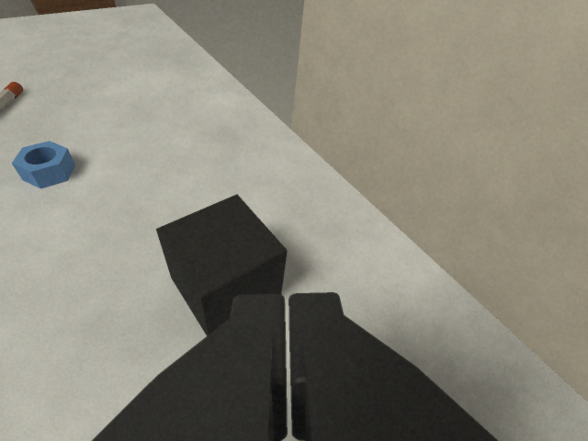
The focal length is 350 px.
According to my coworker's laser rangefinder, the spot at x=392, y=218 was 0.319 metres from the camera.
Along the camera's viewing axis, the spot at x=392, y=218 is 0.319 metres out.
